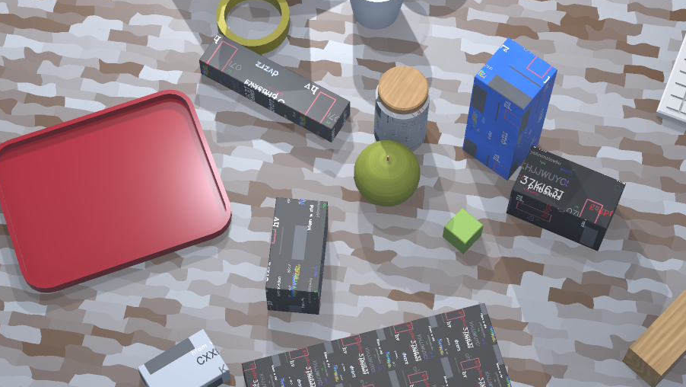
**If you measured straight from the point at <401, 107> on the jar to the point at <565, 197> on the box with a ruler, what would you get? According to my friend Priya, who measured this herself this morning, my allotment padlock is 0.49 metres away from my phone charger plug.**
~0.2 metres

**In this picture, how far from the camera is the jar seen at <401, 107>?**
~1.9 metres

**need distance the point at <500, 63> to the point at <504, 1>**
~0.3 metres

